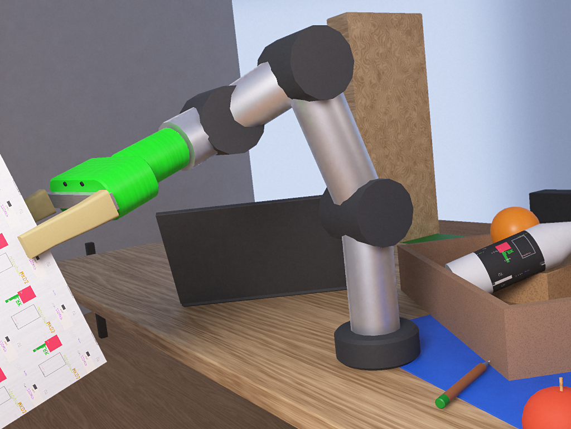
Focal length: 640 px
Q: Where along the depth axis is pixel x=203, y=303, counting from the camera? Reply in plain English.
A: The distance between the lens and pixel x=203, y=303 is 109.5 cm.
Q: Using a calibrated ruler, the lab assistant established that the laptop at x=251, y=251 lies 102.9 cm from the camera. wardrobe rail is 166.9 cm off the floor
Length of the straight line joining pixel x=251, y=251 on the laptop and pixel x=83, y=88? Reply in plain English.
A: In the real scene, pixel x=251, y=251 on the laptop and pixel x=83, y=88 are separated by 385.3 cm, point to point.
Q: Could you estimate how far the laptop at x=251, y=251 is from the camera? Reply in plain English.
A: The z-distance from the camera to the laptop at x=251, y=251 is 102.9 cm.
